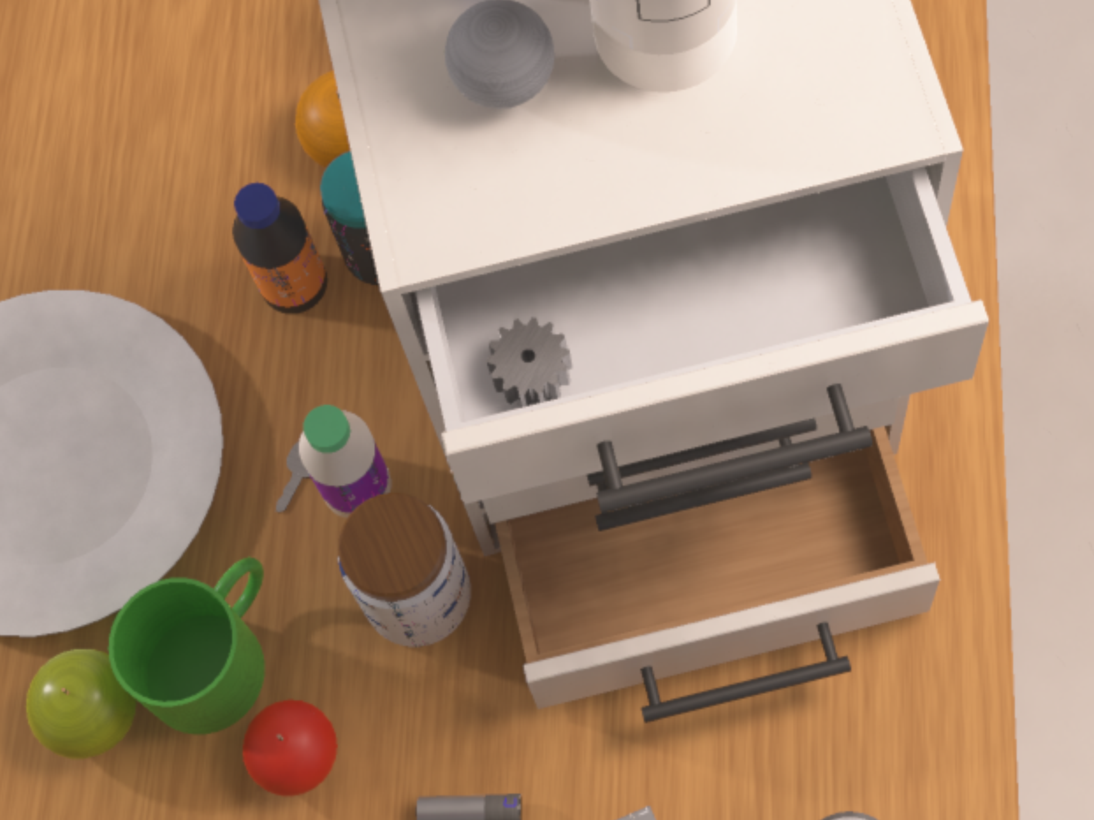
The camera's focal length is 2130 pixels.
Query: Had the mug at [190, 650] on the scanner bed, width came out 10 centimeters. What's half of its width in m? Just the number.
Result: 0.05
